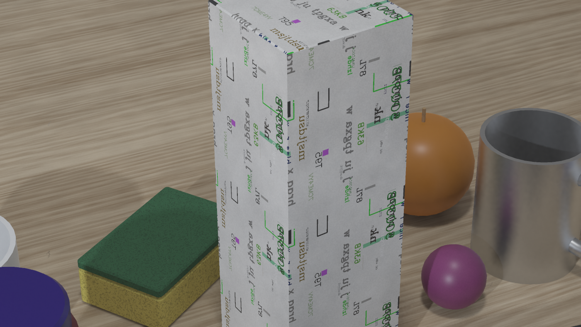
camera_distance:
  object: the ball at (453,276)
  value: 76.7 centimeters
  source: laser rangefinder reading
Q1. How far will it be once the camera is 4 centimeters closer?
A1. 72.7 centimeters.

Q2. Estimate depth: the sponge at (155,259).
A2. ~78.2 centimeters.

